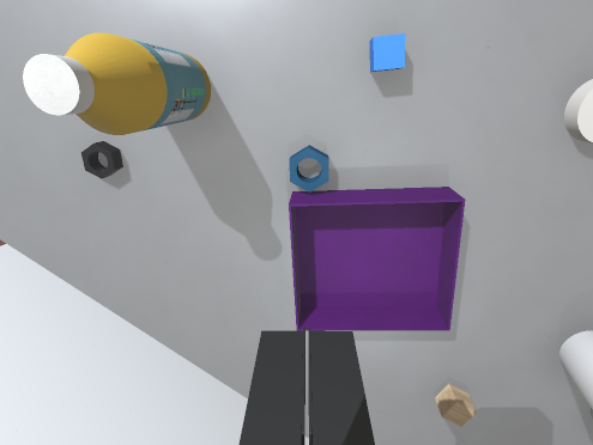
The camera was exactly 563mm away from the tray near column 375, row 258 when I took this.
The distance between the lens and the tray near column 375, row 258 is 563mm.
